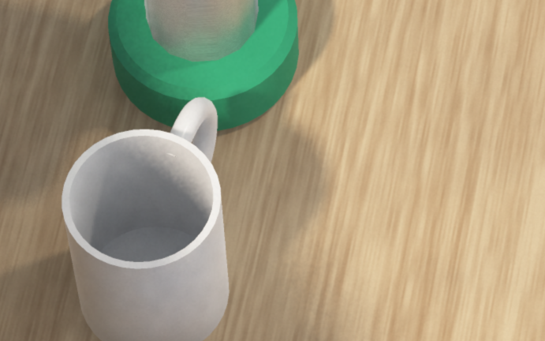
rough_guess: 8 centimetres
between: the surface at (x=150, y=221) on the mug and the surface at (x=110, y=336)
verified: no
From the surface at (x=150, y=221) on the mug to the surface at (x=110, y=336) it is 6 centimetres.
